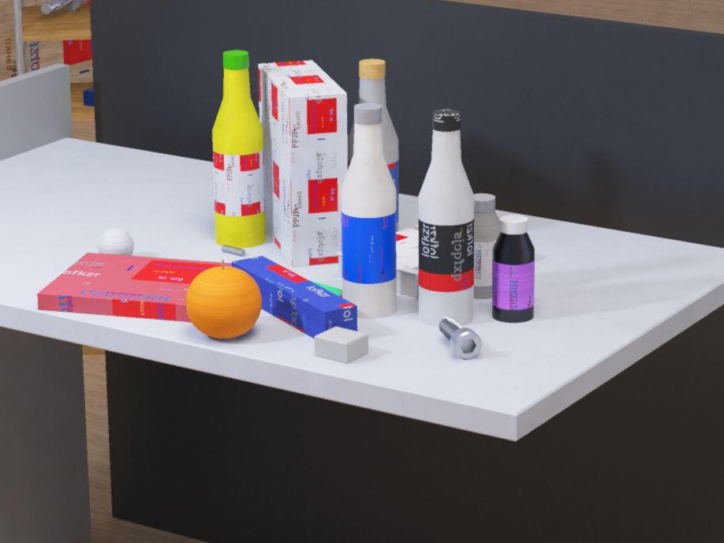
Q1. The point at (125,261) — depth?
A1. 2.81 m.

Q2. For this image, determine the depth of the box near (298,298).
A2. 2.63 m.

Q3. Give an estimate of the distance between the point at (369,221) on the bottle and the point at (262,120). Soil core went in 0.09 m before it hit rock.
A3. 0.36 m.

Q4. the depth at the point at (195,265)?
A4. 2.79 m.

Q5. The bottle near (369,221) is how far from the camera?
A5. 2.64 m.

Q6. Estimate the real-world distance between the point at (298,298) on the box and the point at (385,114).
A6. 0.31 m.

